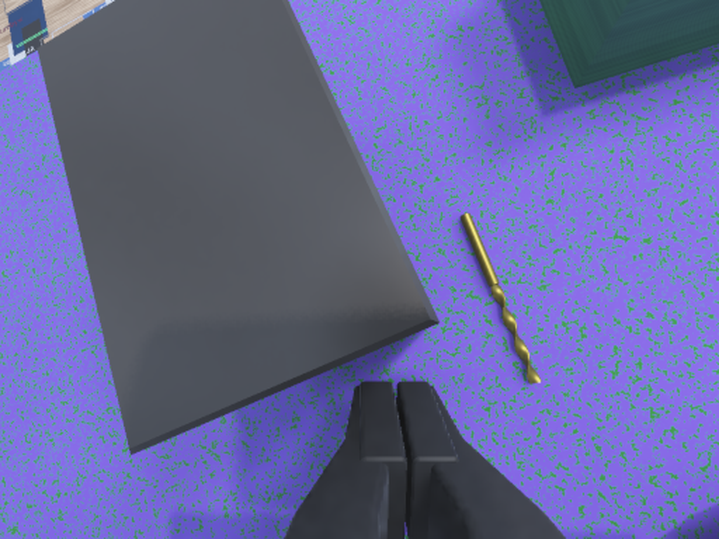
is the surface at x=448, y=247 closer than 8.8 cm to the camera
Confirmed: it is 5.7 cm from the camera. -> yes
